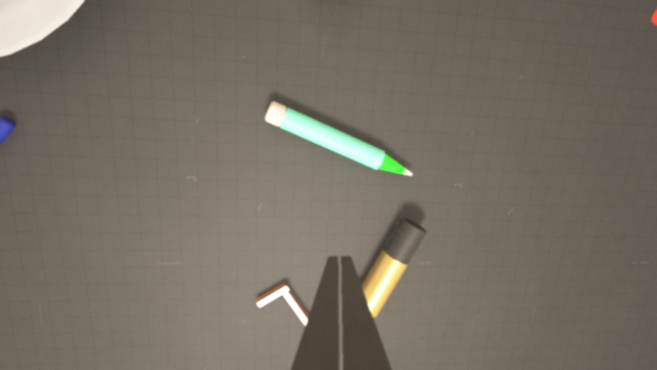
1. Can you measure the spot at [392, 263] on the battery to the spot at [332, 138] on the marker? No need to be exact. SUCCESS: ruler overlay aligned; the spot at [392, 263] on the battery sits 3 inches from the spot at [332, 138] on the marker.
Straight line: 3 inches.
